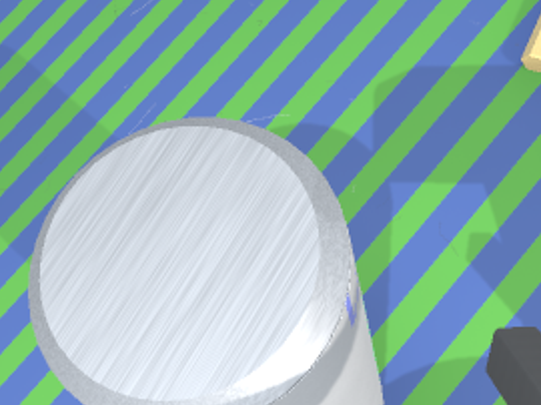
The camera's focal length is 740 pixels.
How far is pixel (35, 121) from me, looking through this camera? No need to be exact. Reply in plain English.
The depth of pixel (35, 121) is 30 cm.
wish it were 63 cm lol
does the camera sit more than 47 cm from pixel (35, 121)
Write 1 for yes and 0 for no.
0
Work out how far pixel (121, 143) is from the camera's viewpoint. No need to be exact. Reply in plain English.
The range from the camera to pixel (121, 143) is 13 cm.
